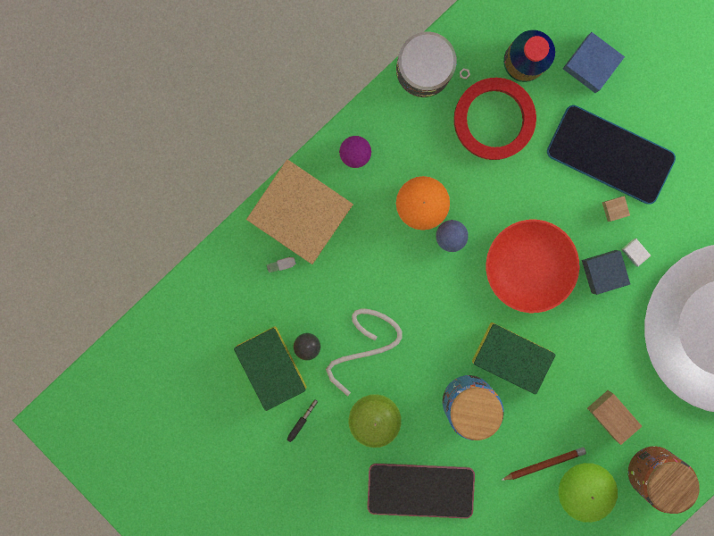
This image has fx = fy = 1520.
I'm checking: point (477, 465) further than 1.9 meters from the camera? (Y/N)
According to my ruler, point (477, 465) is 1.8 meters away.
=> N.
